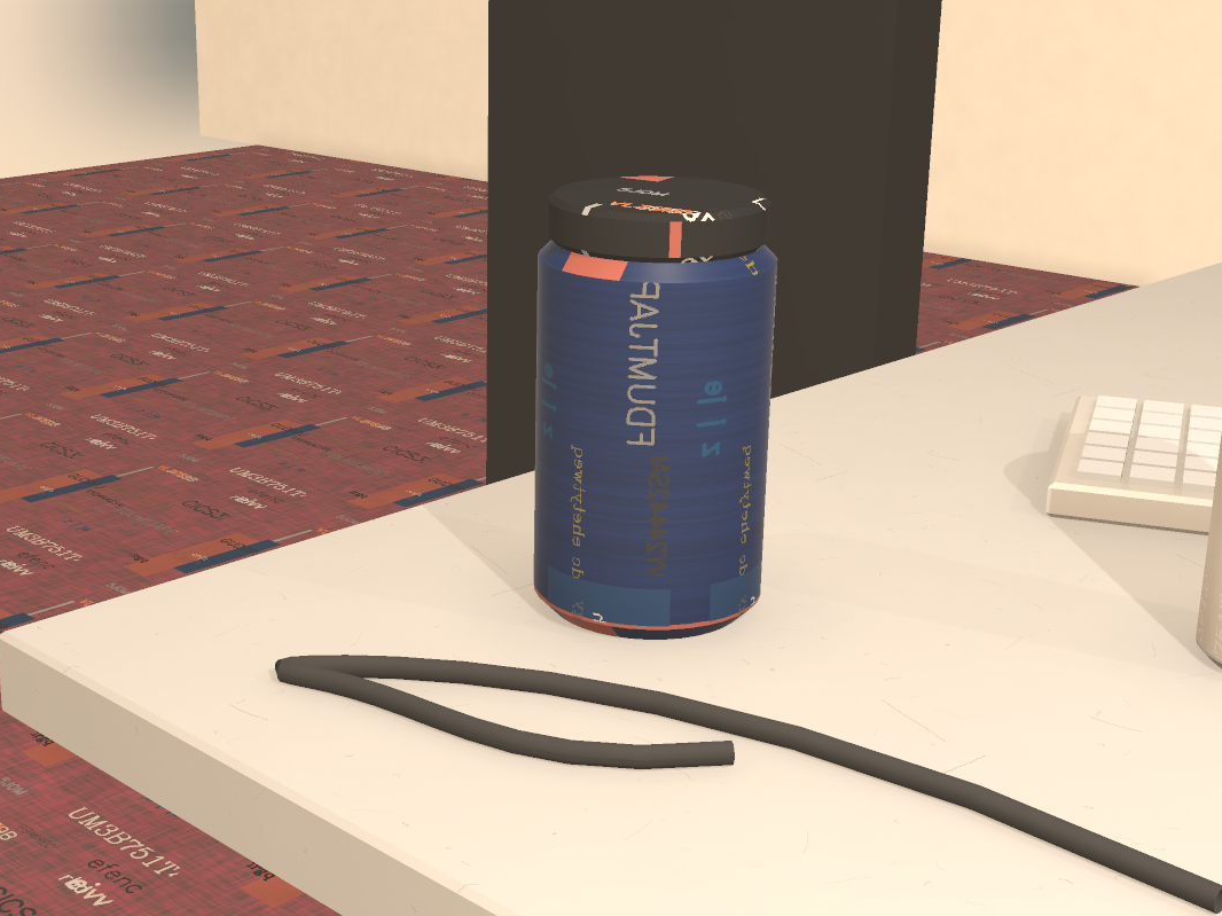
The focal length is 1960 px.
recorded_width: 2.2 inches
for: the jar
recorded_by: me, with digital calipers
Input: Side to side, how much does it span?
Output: 2.2 inches
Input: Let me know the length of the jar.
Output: approx. 4.4 inches
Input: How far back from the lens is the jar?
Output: approx. 17.8 inches
